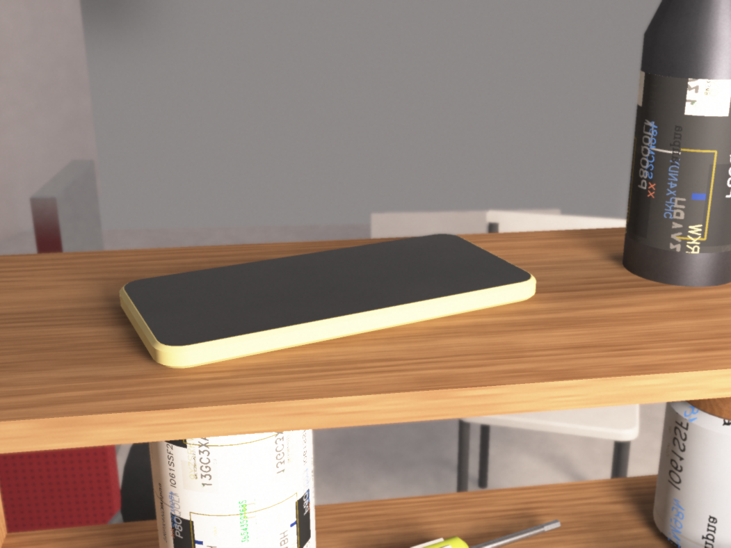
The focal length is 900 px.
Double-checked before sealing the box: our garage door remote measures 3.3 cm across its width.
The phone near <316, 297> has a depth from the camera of 34.4 cm.
